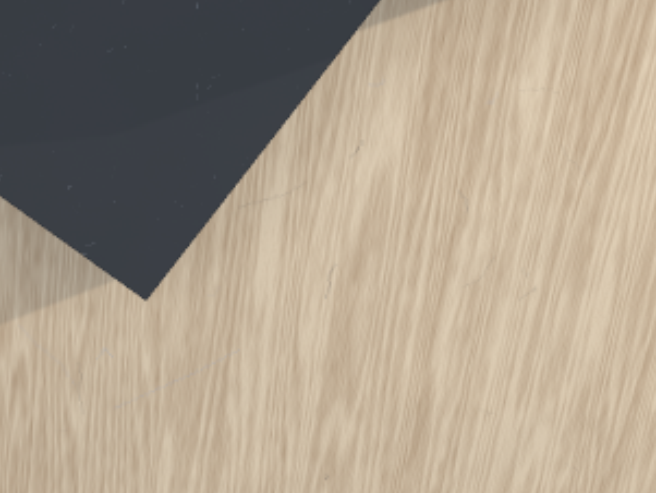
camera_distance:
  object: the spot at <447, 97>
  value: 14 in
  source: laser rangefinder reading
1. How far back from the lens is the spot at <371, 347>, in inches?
14.7 in
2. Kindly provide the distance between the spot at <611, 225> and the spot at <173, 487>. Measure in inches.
6.7 in
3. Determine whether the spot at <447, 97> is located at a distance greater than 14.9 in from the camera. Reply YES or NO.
NO
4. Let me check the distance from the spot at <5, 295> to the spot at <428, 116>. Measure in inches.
5.8 in
